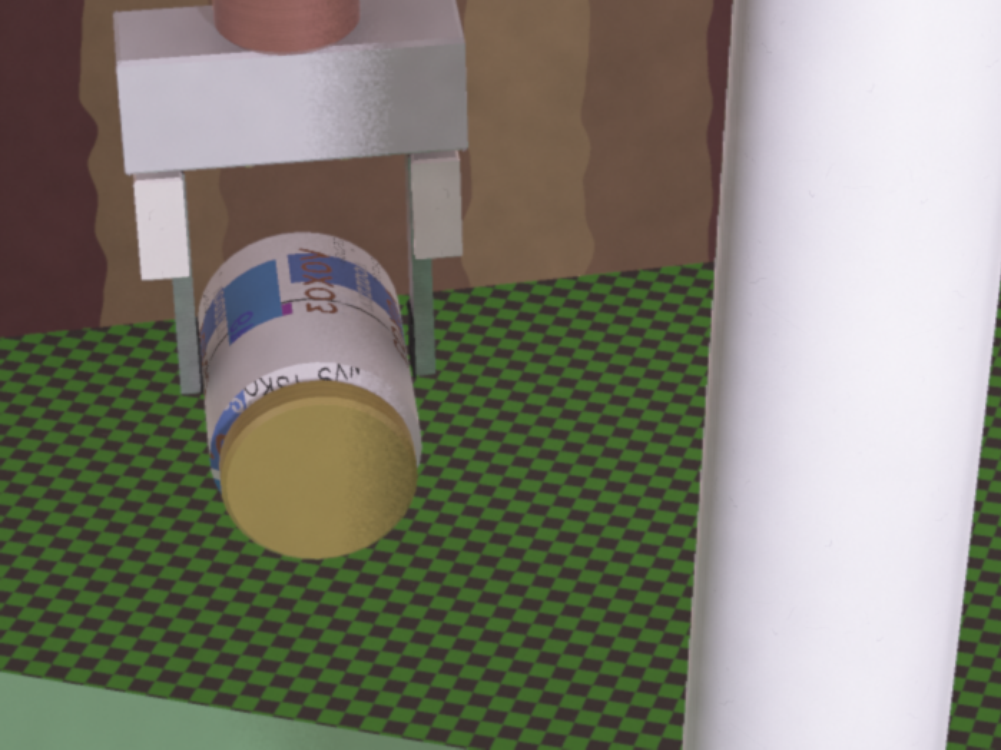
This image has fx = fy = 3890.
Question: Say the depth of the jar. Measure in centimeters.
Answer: 140

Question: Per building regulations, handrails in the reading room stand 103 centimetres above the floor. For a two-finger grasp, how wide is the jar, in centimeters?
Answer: 8

